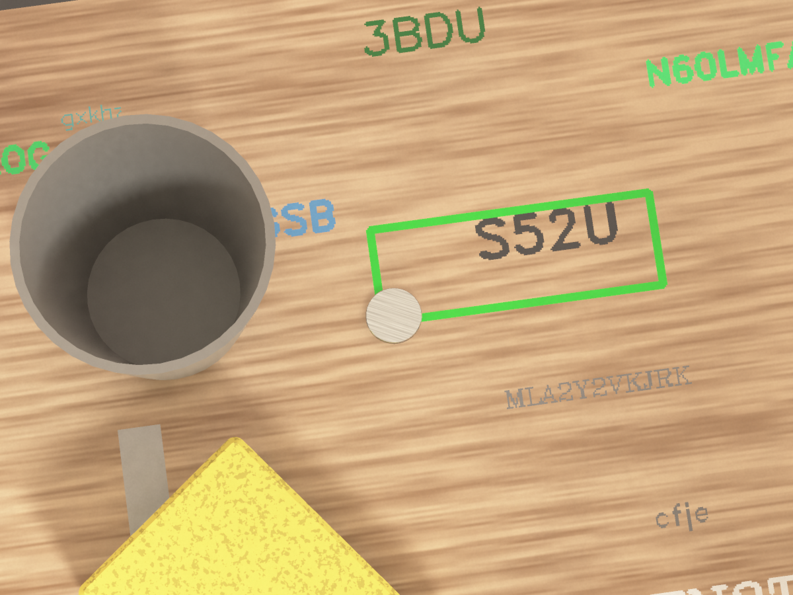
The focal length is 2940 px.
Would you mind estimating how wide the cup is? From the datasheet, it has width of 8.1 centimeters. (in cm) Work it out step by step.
Real size = 8.1 cm (as stated)
Answer: 8.1 cm
